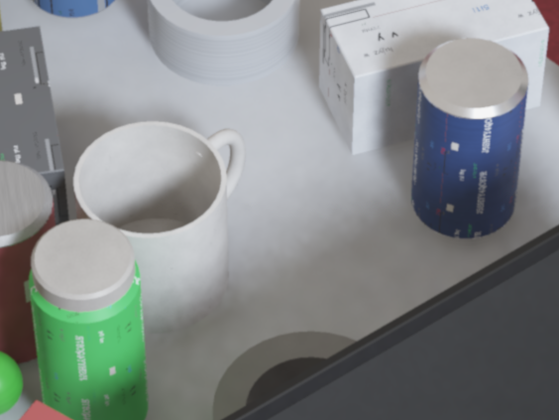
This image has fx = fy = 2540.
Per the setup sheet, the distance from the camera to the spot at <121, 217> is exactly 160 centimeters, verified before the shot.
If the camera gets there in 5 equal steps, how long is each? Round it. That comes to 32 centimeters.
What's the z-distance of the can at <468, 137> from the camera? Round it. The depth is 153 centimeters.
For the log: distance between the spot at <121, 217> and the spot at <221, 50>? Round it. I get 14 centimeters.
